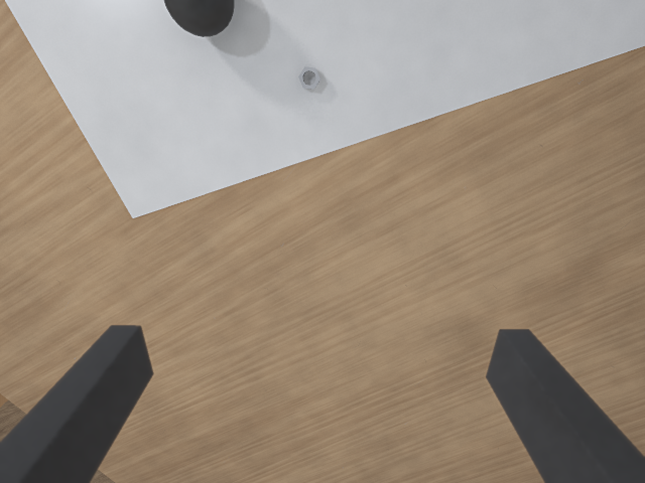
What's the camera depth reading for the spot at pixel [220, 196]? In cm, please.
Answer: Approx. 26.8 centimeters.
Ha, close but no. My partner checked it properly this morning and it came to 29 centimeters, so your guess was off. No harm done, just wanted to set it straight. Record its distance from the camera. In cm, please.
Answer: 29 centimeters.
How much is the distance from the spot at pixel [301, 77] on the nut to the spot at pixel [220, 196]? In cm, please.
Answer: Approx. 11.6 centimeters.
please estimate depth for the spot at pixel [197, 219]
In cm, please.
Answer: Approx. 29.9 centimeters.
